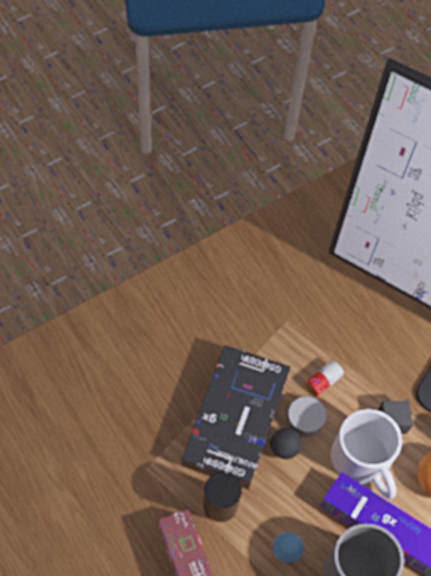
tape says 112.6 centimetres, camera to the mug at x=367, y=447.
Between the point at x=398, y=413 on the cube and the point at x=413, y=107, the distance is 39 centimetres.
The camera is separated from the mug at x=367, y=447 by 112.6 centimetres.
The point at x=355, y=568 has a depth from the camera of 105.7 centimetres.
